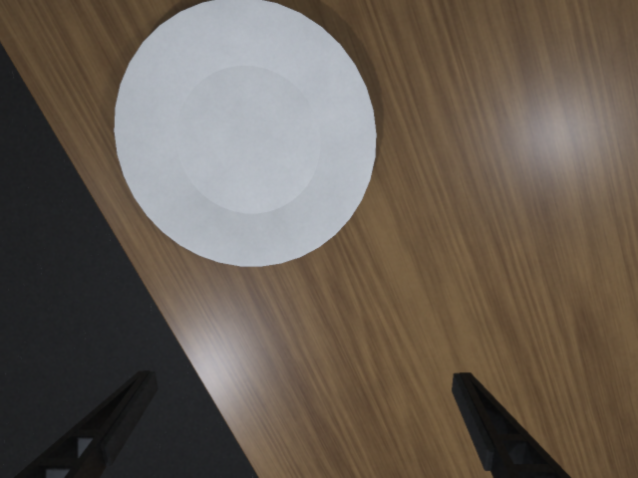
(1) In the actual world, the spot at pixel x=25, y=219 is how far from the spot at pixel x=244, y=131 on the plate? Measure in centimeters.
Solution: 123.4 centimeters.
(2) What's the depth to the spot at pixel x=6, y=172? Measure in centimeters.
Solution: 124.9 centimeters.
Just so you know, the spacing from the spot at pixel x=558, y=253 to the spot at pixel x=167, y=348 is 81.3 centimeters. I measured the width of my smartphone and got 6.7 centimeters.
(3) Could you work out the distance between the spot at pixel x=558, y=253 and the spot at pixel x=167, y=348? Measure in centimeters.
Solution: 81.3 centimeters.
